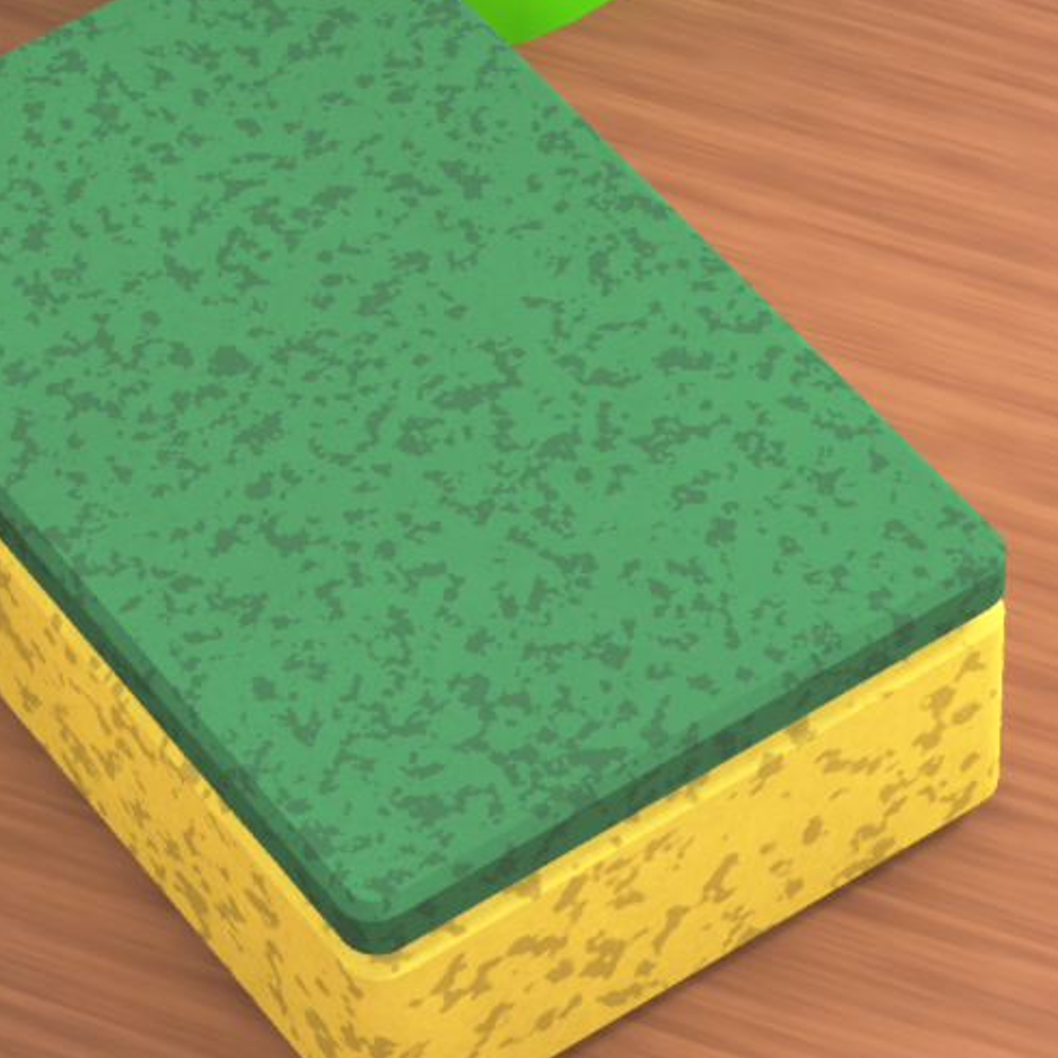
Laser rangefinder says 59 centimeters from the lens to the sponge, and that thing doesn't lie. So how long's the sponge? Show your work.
Depth = 59.0 cm (your figure)
Endpoints: (24, 43), (762, 929)
Apparent span = √((762 − 24)² + (929 − 43)²) = 1153 px
Focal length ≈ 5920 px
Physical span = depth × apparent span ÷ focal length = 59.0 × 1153 ÷ 5920 = 11.5 cm
